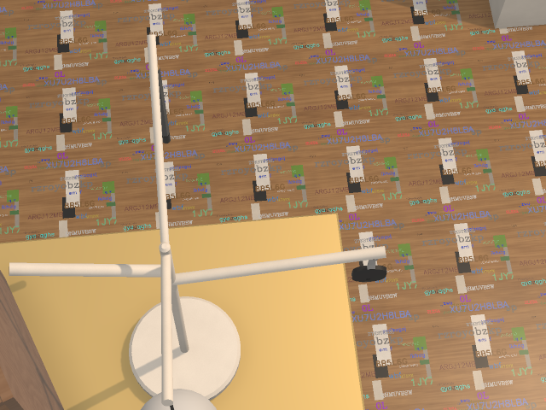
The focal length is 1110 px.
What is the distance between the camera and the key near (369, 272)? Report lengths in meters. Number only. 0.887
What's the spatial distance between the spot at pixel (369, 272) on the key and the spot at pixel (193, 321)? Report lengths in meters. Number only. 0.234
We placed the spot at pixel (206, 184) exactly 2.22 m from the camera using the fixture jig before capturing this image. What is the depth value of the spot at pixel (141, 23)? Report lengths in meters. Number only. 2.369
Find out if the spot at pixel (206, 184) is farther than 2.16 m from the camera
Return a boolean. True
